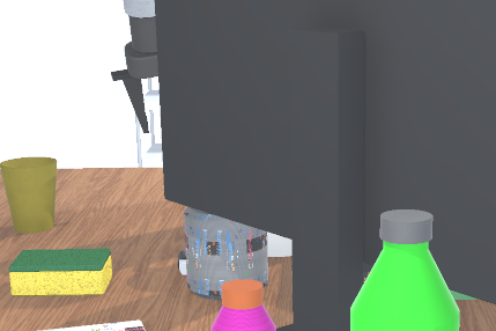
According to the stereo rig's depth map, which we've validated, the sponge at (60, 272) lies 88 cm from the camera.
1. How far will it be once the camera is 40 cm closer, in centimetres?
48 cm
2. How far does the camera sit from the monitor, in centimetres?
62.6 cm
